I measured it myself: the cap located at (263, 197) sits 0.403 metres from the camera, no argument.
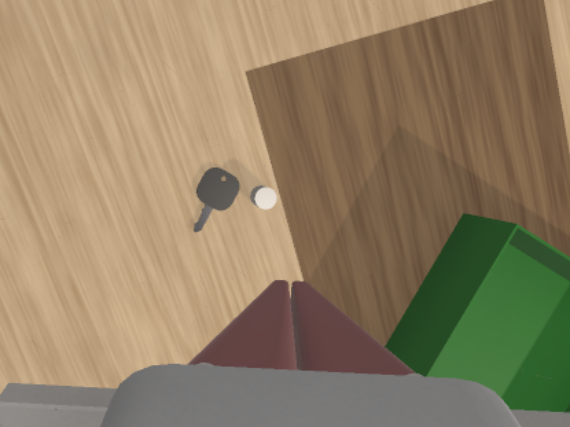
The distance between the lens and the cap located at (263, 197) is 0.403 metres.
